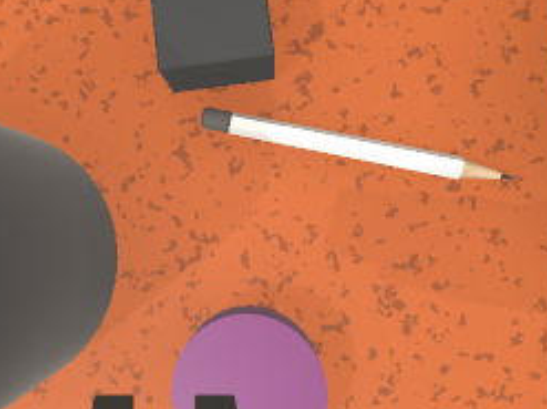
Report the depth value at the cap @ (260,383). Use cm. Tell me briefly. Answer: The camera is separated from the cap @ (260,383) by 19.1 cm.
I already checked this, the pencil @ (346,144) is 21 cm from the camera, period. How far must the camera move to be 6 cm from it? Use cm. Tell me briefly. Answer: That would be 15 cm.
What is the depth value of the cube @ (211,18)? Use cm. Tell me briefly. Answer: The cube @ (211,18) has a depth from the camera of 18.3 cm.
